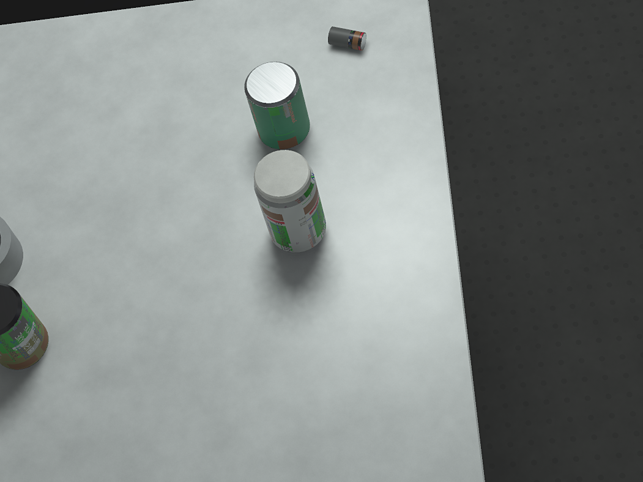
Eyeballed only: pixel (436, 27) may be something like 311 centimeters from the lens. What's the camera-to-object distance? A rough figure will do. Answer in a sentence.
The depth of pixel (436, 27) is 260 centimeters.
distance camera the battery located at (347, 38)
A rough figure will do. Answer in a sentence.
The battery located at (347, 38) is at a depth of 174 centimeters.
